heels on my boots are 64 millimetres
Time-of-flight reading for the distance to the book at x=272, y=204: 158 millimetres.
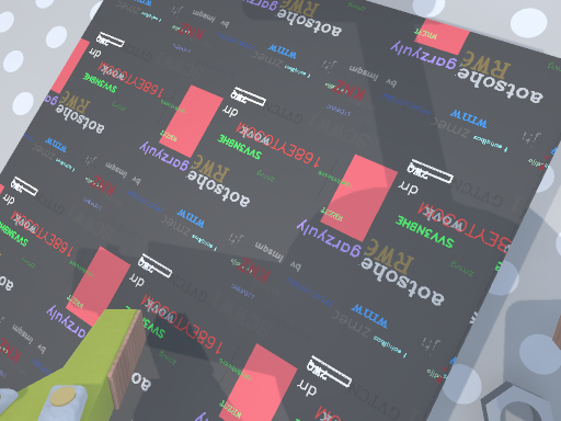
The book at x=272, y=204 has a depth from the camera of 158 millimetres.
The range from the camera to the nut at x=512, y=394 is 147 millimetres.
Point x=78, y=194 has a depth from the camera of 180 millimetres.
